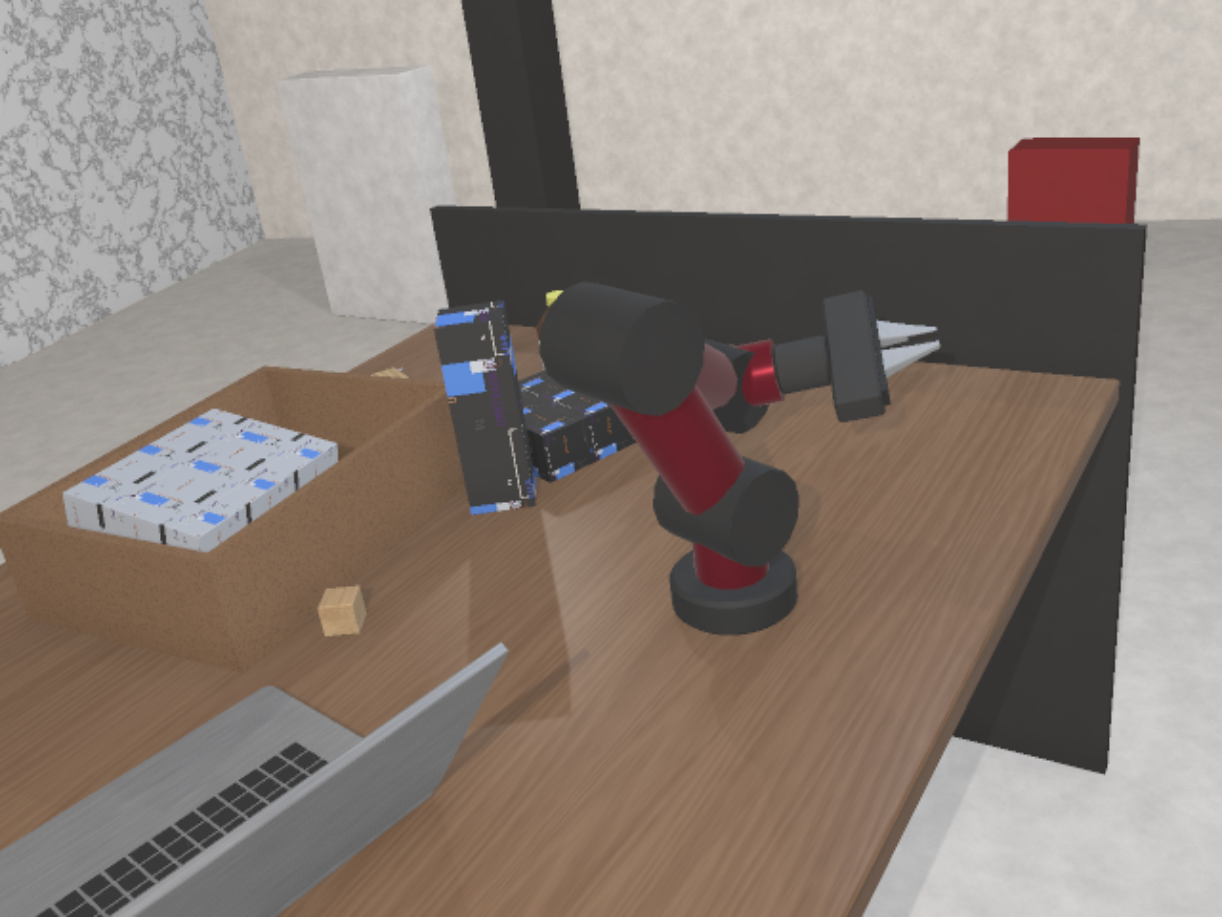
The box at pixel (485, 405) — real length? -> Around 8.9 inches long.
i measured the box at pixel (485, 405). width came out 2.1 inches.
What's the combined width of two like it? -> Going by the figure you gave, it's 4.2 inches.
